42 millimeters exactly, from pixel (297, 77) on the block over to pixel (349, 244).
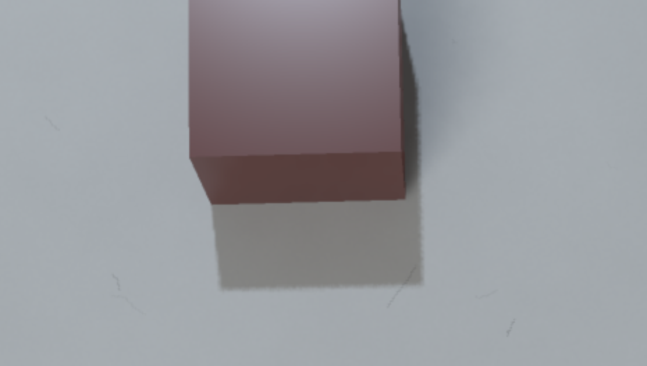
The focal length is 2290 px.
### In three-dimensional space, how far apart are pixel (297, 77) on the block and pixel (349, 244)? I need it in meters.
0.042 metres

